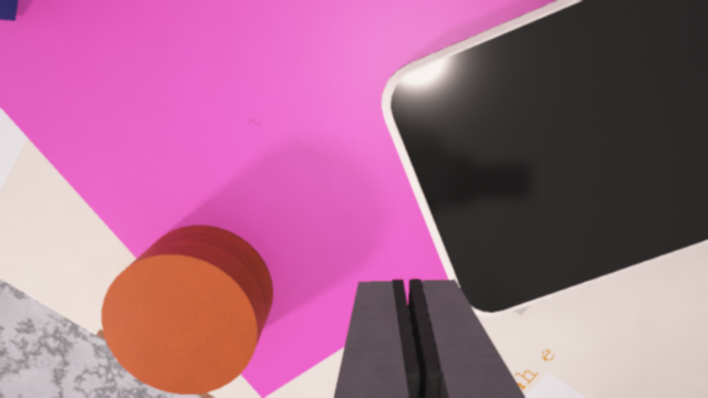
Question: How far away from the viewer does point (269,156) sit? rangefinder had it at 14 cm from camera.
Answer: 14 cm

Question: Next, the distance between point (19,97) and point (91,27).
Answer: approximately 2.8 cm

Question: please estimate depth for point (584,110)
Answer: approximately 12.6 cm

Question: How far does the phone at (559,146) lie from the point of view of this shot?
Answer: approximately 12.8 cm

